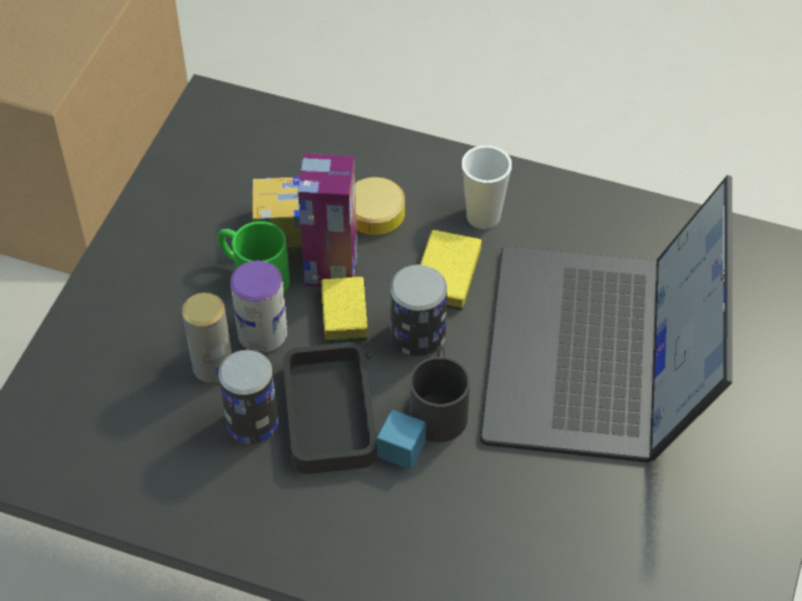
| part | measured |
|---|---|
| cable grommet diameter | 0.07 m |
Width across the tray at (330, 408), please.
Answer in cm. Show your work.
Depth: about 200.2 cm
Edges: (288, 412), (371, 403)
Apparent size = sqrt((371 - 288)^2 + (412 - 403)^2) = 83 px
Focal length: about 1570 px
True size = depth * apparent size / focal length = 200.2 * 83 / 1570 = 10.6 cm
